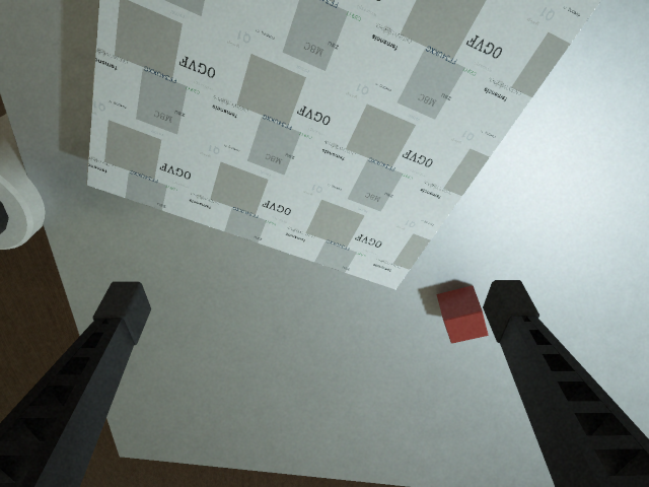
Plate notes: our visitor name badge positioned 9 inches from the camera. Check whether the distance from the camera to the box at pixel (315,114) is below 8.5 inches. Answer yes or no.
no
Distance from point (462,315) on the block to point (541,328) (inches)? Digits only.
10.4
